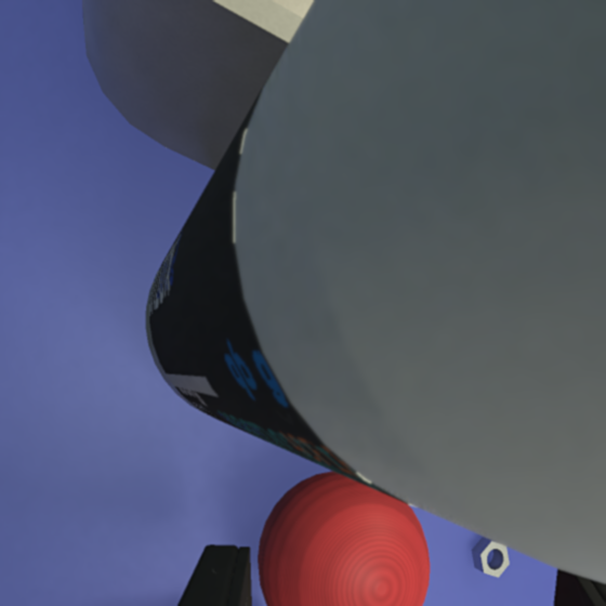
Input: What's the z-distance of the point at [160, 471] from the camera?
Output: 0.153 m
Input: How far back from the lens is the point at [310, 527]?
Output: 0.13 m
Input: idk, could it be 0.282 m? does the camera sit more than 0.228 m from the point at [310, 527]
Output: No
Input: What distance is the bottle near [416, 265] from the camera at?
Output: 0.029 m
